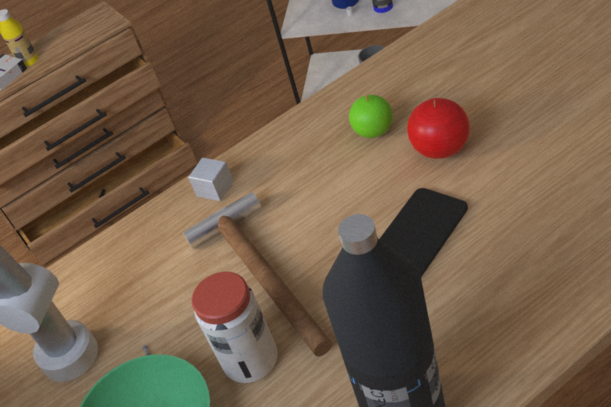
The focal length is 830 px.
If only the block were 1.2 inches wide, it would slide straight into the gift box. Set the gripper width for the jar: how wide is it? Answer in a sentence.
The true width of the jar is 2.6 inches.
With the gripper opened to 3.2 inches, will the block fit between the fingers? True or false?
true
